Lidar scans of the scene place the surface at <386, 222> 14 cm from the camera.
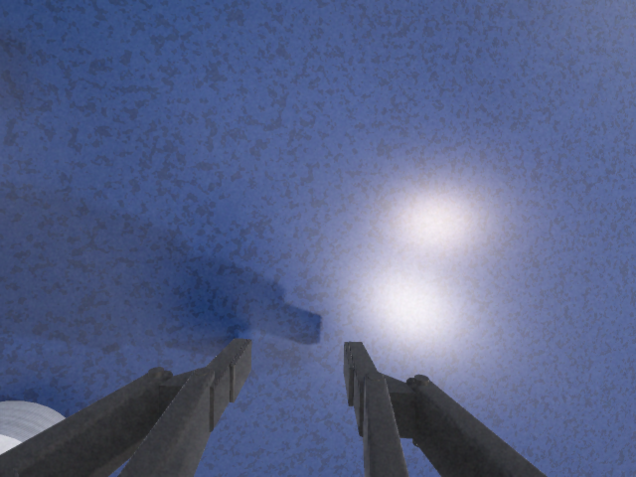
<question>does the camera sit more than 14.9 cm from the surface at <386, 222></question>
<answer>No</answer>
